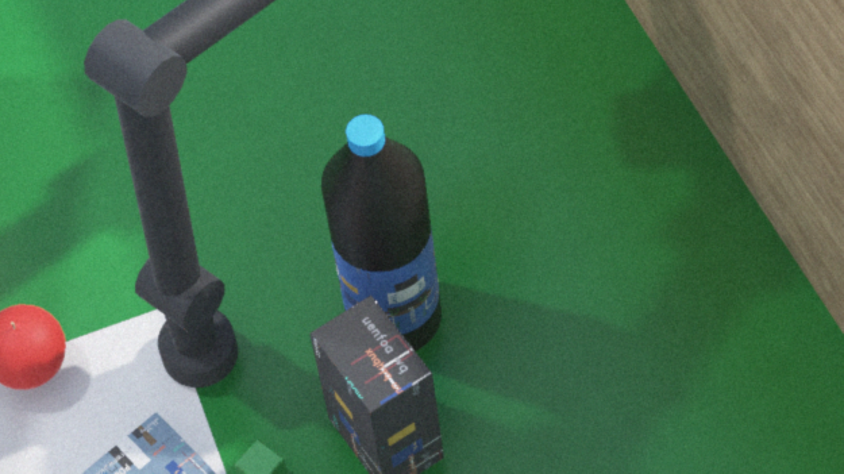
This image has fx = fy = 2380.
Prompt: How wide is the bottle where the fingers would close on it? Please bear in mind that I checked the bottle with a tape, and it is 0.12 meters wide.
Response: No need to estimate: it's 0.12 meters.

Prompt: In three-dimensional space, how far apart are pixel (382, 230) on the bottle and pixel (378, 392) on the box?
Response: It comes to 0.19 meters.

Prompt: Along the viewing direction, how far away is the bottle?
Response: It's 2.75 meters away.

